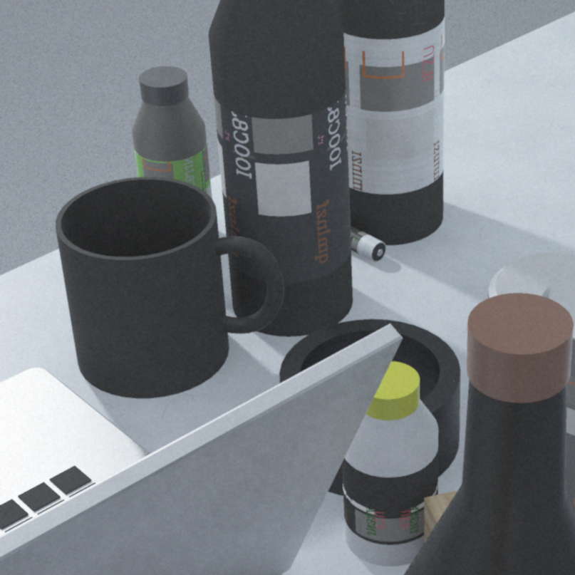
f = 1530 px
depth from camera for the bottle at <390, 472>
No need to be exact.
29 inches
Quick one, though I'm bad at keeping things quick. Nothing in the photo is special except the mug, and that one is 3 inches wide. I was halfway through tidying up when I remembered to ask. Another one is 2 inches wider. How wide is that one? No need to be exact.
5 inches
